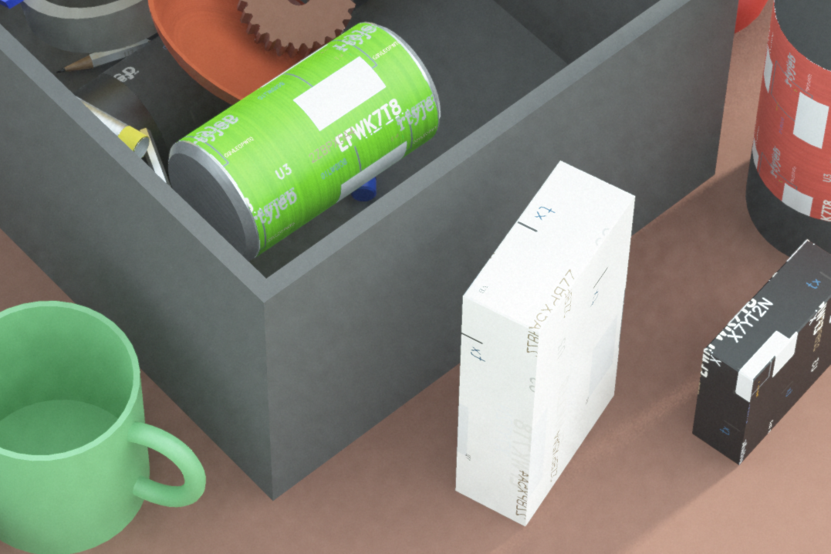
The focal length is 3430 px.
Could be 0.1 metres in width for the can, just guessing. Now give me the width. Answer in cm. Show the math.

Distance ~ 162.9 cm
Edges: (268, 82), (345, 196)
Apparent size = sqrt((345 - 268)**2 + (196 - 82)**2) = 138 px
Real size = distance * apparent size / focal length = 162.9 * 138 / 3430 = 6.6 cm
